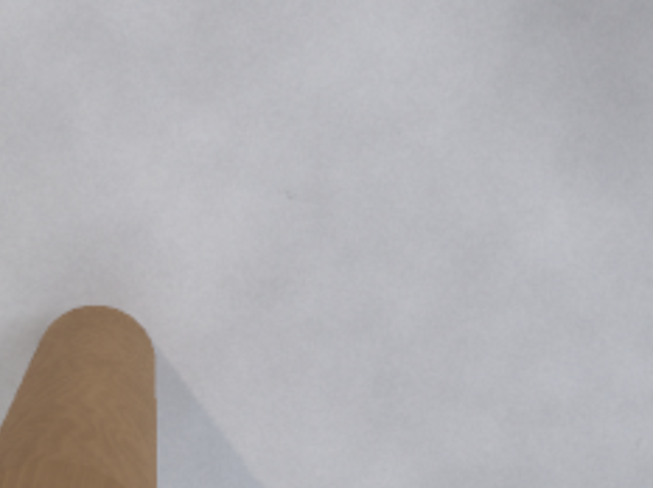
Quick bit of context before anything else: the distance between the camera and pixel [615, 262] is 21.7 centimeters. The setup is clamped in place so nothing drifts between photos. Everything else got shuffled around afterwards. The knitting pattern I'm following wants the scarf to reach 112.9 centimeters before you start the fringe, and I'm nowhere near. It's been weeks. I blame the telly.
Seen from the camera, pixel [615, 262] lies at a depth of 21.7 centimeters.
